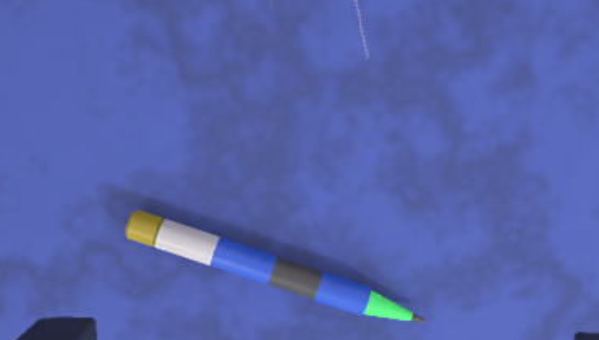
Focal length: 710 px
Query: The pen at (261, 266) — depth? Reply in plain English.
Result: Around 22.5 cm.
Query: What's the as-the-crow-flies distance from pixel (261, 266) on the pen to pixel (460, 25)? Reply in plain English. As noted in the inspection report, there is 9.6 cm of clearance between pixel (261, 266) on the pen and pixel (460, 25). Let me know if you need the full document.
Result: It's 9.6 cm.
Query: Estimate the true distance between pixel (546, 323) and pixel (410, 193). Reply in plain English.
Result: Straight line: 6.5 cm.
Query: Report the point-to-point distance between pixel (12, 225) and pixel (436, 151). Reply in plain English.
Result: It comes to 13.9 cm.
